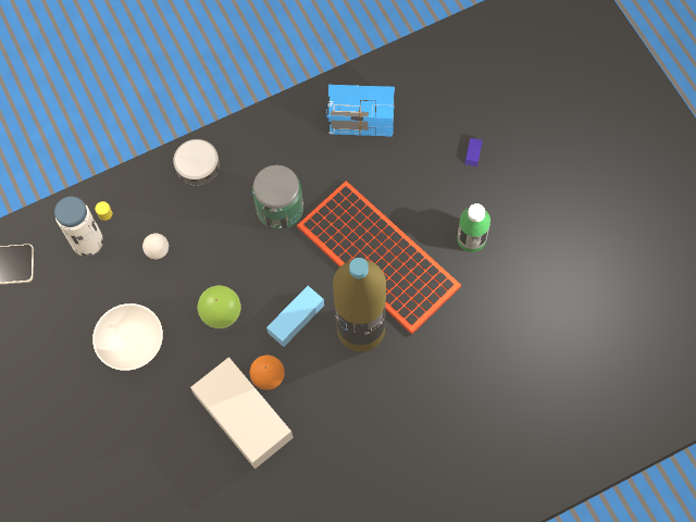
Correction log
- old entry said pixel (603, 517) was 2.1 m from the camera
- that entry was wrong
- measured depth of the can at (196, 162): 2.3 m
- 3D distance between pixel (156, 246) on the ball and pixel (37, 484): 0.5 m
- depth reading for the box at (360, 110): 2.3 m
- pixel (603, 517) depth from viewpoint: 2.8 m
